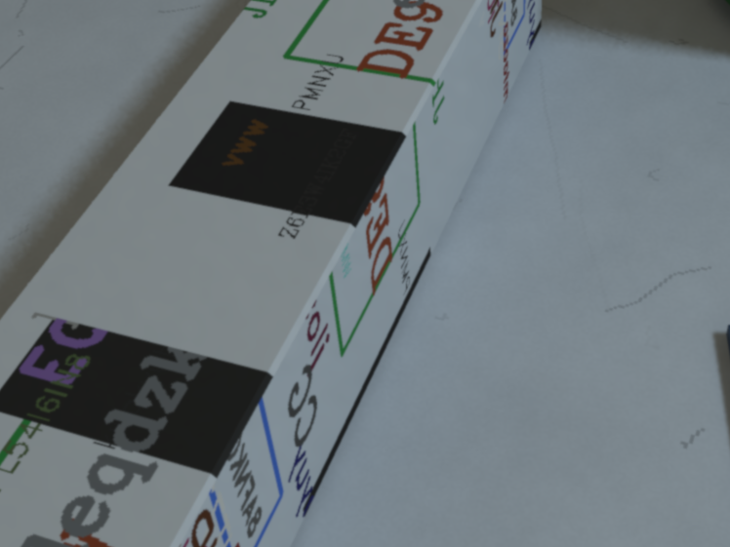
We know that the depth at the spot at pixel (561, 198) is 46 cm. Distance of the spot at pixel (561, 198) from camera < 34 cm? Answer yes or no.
No.
